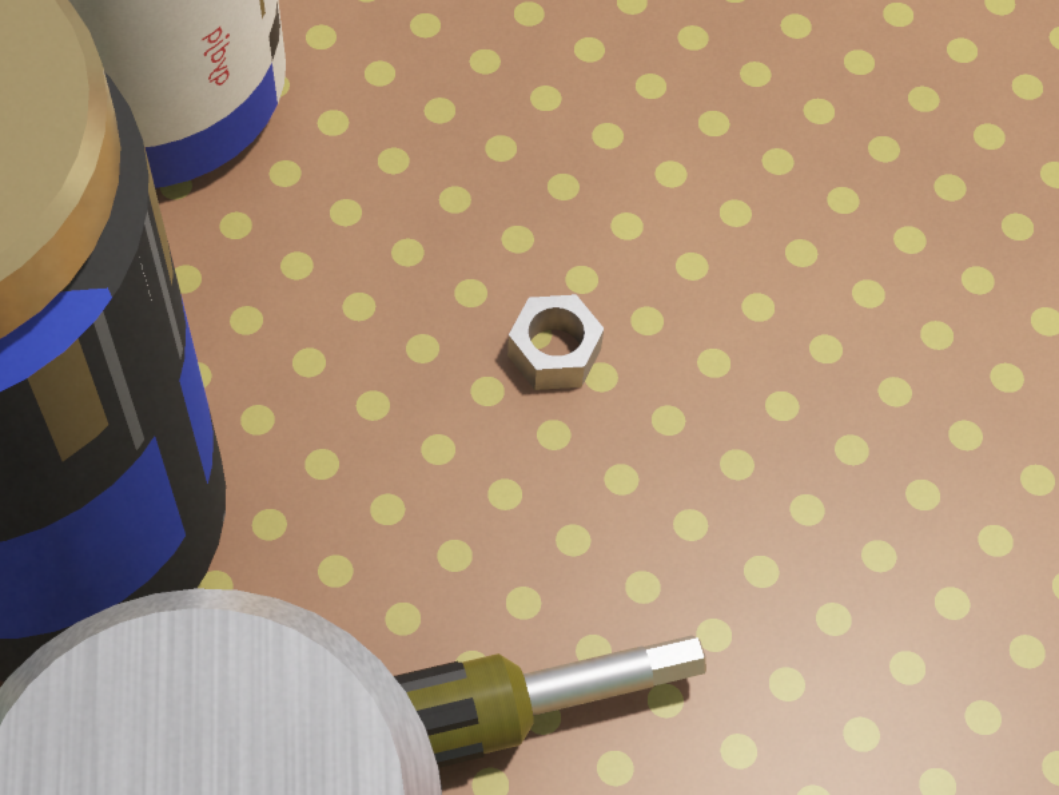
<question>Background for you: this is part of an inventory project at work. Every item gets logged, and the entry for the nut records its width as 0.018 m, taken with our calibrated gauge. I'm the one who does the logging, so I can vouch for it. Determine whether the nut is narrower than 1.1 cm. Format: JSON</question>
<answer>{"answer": false}</answer>
